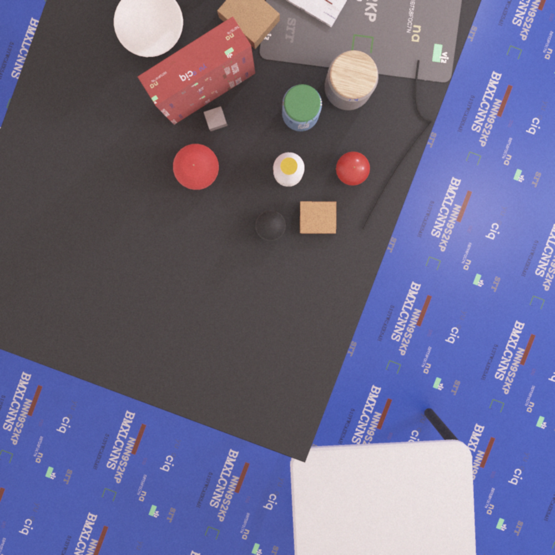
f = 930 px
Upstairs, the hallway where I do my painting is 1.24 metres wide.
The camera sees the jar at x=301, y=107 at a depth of 1.61 metres.
